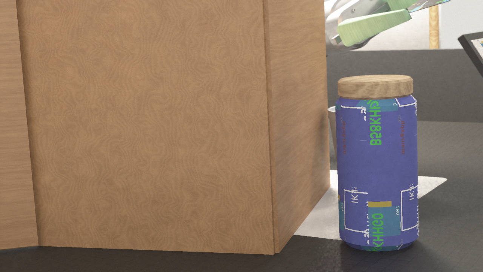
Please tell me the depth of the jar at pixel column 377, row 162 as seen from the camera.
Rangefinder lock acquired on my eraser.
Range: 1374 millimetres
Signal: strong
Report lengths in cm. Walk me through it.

Actual size ≈ 14.9 cm
Endpoints: (374, 75), (380, 250)
Size in the image = √((380 - 374)² + (250 - 75)²) = 175 px
Focal length ≈ 820 px
Depth = focal length · actual size / size in the image = 820 · 14.9 / 175 = 69.8 cm
